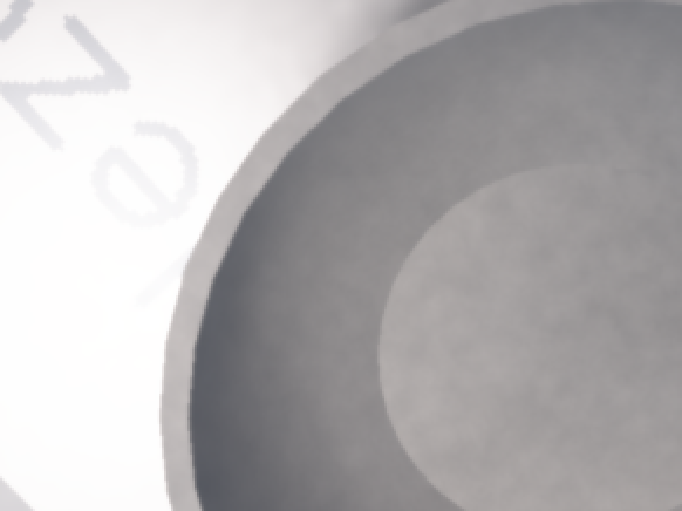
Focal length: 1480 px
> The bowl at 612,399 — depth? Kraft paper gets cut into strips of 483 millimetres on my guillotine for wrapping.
176 millimetres
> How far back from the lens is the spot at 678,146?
167 millimetres
